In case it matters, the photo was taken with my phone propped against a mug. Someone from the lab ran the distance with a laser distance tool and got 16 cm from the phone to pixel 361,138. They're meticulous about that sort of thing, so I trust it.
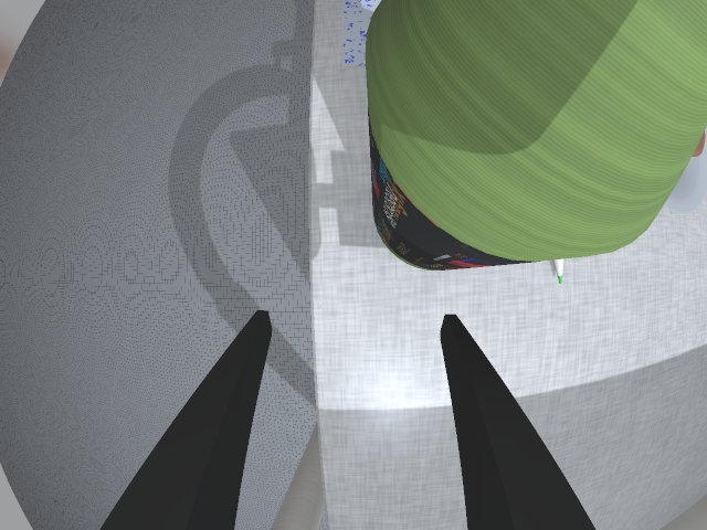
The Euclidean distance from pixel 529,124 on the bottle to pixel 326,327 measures 14.4 cm.
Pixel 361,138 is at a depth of 16 cm.
